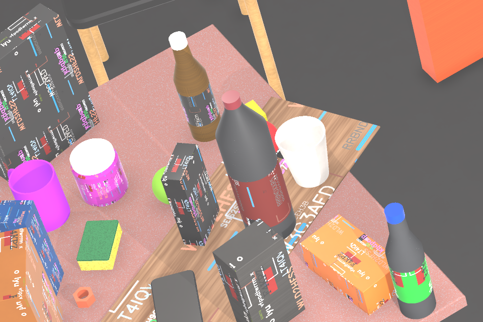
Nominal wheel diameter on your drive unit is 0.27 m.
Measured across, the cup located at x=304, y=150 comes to 0.08 m.
